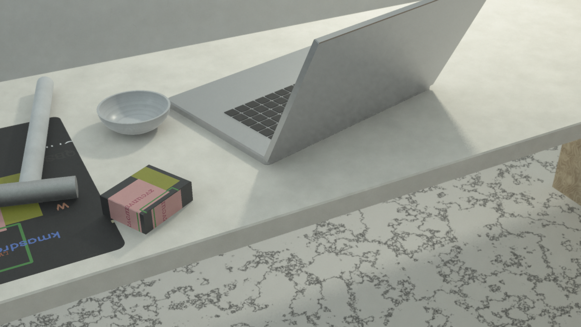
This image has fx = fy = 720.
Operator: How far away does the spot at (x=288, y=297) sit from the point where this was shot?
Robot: 162.6 centimetres
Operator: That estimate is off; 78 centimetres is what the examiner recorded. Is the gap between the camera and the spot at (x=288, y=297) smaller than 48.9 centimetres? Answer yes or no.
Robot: no
